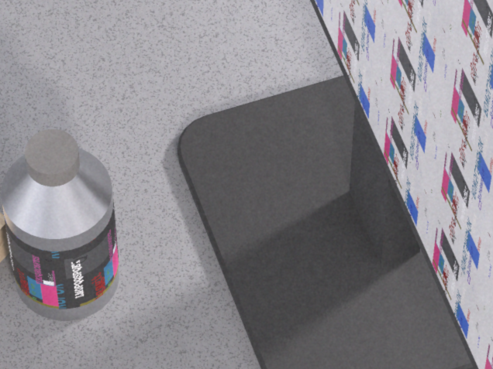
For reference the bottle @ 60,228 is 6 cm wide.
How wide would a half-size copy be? It works out to 3 cm.
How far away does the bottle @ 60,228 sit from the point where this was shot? That's 140 cm.
